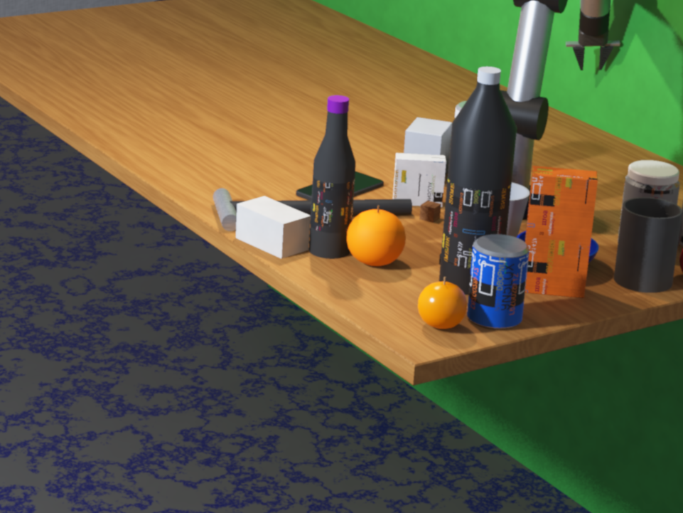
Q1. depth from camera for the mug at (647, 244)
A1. 251 cm

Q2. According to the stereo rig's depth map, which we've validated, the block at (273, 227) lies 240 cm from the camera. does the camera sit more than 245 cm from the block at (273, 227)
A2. no

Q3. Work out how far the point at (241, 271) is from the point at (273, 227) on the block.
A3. 170 cm

